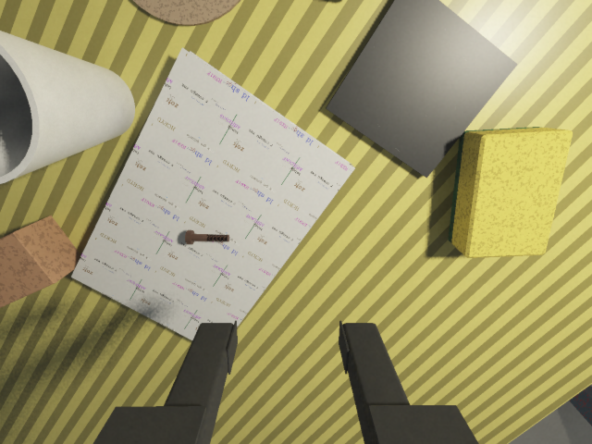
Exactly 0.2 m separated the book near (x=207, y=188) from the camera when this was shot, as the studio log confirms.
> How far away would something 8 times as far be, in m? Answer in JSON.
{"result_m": 1.6}
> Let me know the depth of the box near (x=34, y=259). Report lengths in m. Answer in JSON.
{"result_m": 0.199}
